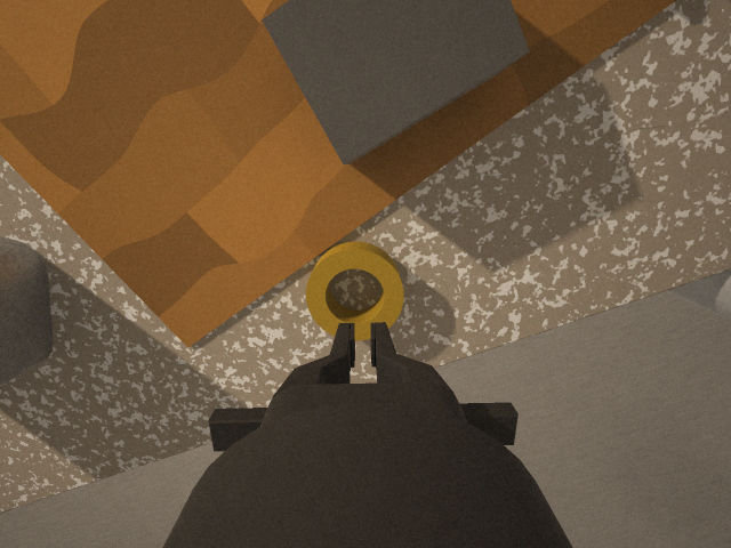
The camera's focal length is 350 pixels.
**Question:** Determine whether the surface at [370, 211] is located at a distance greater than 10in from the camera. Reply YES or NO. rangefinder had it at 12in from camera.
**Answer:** YES

